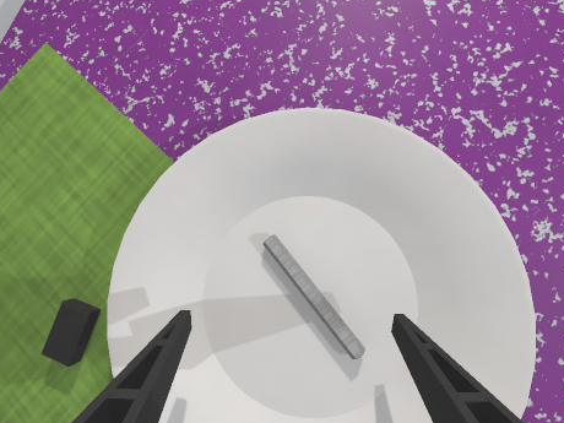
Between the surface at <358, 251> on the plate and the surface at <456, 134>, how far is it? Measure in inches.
3.4 inches
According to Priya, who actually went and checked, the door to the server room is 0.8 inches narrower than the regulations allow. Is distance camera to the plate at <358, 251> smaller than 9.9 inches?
Yes
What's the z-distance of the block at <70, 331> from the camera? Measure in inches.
6.5 inches
